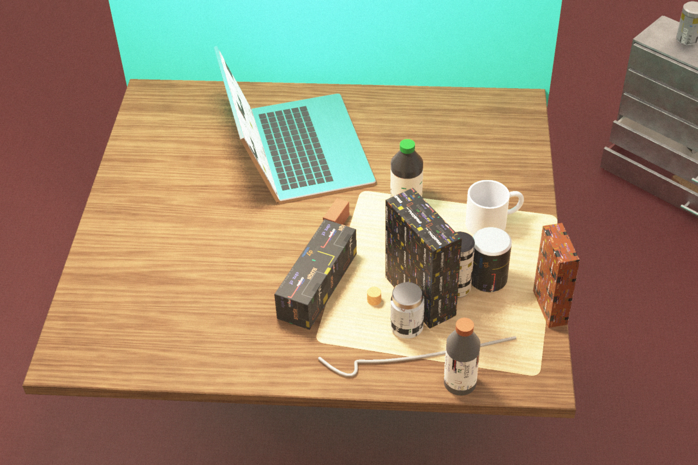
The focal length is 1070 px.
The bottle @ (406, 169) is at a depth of 2.12 m.
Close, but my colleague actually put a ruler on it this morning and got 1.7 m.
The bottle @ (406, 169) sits 1.7 m from the camera.
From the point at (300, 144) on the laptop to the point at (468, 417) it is 0.82 m.
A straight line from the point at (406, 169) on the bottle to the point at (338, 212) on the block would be 0.13 m long.
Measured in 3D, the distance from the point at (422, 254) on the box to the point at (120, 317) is 0.48 m.
